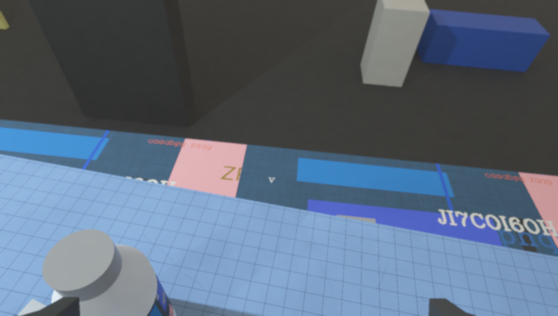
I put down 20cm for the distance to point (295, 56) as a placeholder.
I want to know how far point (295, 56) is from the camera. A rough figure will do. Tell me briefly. About 215cm from the camera.
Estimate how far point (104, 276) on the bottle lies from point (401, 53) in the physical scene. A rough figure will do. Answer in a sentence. I get 194cm.
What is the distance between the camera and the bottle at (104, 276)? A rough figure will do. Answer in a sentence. It's about 15cm away.
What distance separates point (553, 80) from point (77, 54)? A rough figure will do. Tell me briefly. roughly 268cm
